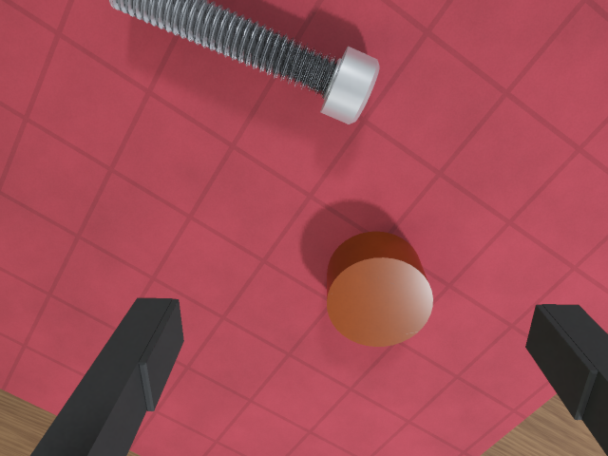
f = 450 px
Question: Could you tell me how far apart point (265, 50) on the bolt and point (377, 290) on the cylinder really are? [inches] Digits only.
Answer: 5

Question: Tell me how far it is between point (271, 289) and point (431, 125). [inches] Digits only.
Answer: 5.1

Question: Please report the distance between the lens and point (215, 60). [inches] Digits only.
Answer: 8.6

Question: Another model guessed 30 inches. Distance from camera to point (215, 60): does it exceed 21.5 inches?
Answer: nope

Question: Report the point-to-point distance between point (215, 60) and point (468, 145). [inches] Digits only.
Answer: 5.3

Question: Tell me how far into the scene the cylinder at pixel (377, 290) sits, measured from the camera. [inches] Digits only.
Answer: 9

